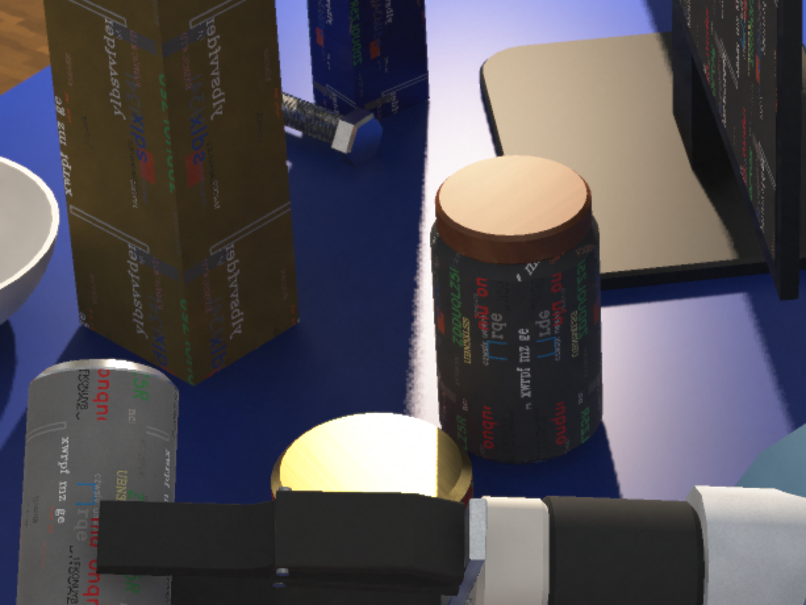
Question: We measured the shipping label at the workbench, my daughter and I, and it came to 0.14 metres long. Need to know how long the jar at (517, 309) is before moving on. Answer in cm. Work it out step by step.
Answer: Depth ≈ 156.4 cm
Endpoints: (512, 155), (521, 463)
Span in pixels = sqrt((521 - 512)^2 + (463 - 155)^2) = 308 px
Focal length ≈ 3600 px
Real span = depth * span in pixels / focal length = 156.4 * 308 / 3600 = 13.4 cm
